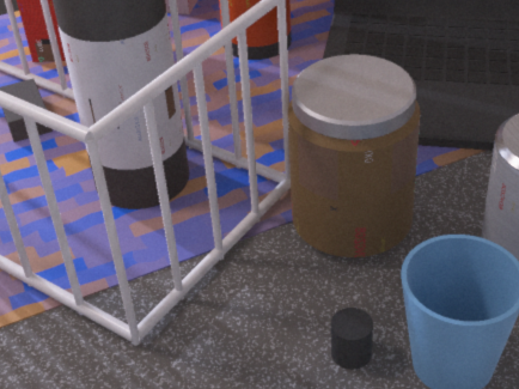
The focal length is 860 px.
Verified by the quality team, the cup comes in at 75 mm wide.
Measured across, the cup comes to 75 mm.
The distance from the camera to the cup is 631 mm.
